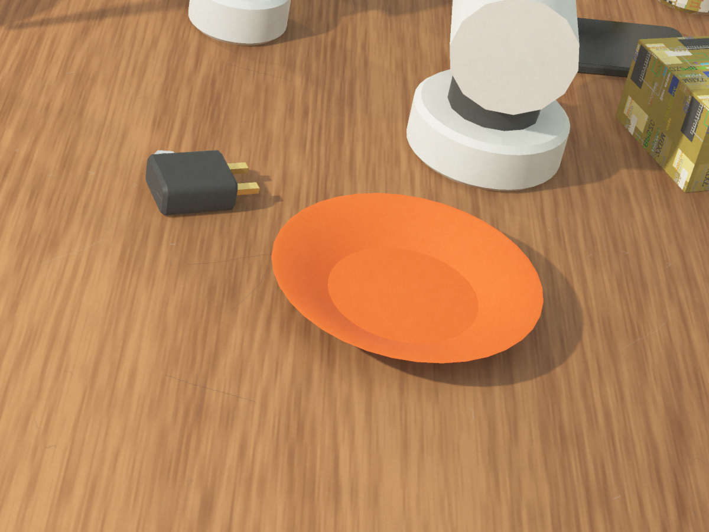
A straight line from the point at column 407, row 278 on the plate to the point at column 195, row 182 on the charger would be 13.8 cm long.
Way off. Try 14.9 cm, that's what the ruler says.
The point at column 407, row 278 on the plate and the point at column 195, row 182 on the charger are 14.9 cm apart.
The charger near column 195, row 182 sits 98.4 cm from the camera.
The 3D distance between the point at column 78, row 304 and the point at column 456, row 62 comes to 30.6 cm.
